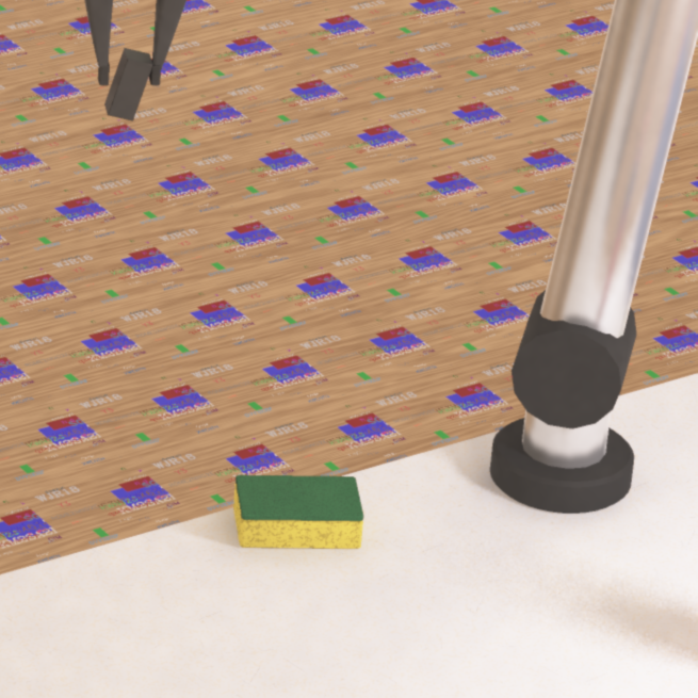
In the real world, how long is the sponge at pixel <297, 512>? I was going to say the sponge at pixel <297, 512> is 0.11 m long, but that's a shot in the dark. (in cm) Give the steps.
Depth ≈ 398.3 cm
Edge pixels: (234, 512), (362, 512)
Size in pixels = 362 − 234 = 128 px
Focal length ≈ 4350 px
True size = depth × size in pixels ÷ focal length = 398.3 × 128 ÷ 4350 = 11.7 cm
